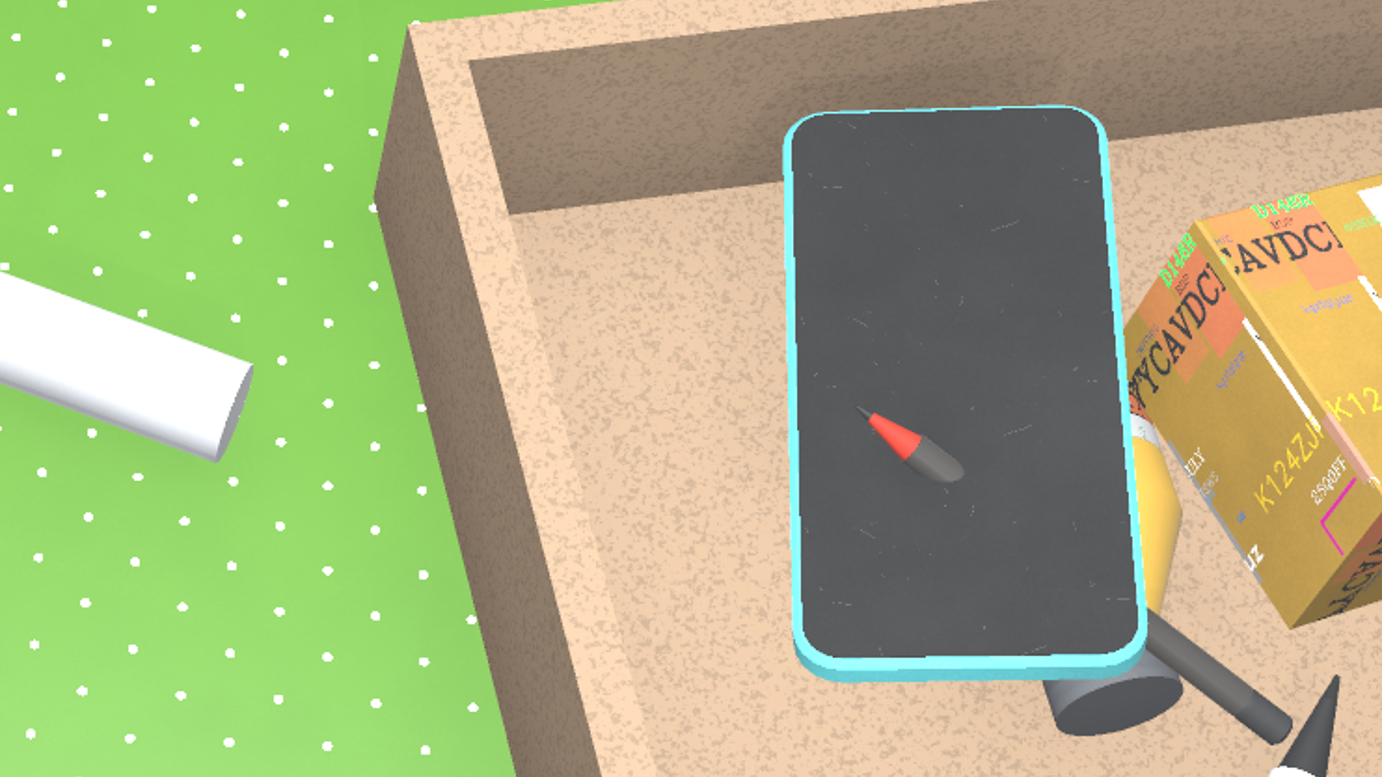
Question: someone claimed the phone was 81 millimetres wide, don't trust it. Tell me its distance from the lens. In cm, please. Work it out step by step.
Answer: Actual size ≈ 7.5 cm
Edge pixels: (788, 397), (1126, 391)
Size in pixels = √((1126 − 788)² + (397 − 391)²) = 338 px
Focal length ≈ 4050 px
Distance = focal length × actual size ÷ size in pixels = 4050 × 7.5 ÷ 338 = 89.9 cm
